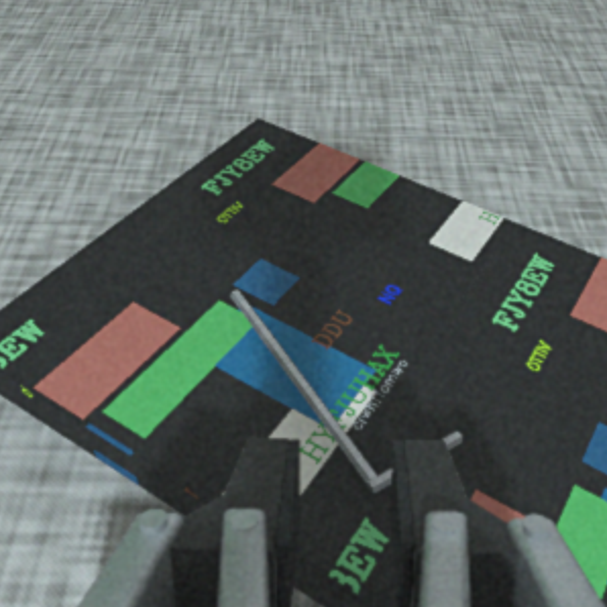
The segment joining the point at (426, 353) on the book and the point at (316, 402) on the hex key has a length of 1.5 in.
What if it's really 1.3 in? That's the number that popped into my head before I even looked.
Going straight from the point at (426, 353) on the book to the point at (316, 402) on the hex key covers 1.5 in.
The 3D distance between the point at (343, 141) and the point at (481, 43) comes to 4.9 in.
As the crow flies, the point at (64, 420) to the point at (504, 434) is 4.7 in.
